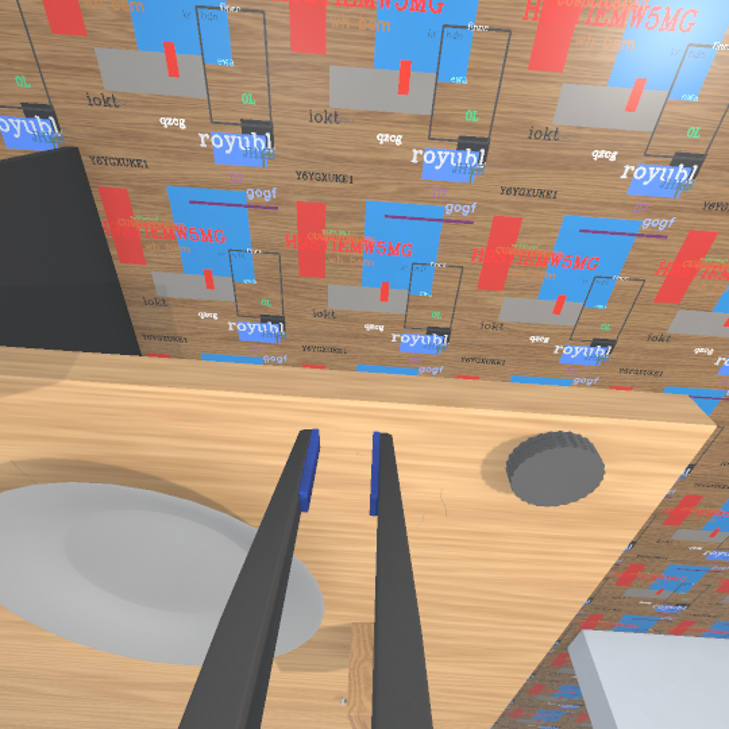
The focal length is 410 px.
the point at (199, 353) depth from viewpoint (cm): 96.2
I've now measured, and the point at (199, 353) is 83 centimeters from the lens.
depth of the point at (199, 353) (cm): 83
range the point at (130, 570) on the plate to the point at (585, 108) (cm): 73.6
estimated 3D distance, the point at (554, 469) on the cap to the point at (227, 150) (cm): 63.7
